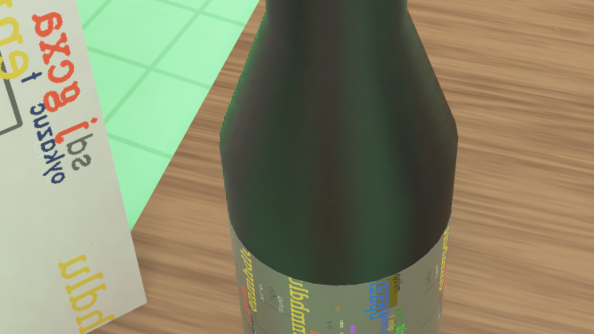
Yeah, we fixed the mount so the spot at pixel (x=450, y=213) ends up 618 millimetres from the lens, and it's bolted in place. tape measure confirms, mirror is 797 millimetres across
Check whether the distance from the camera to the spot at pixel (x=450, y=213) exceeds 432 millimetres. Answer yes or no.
Yes.
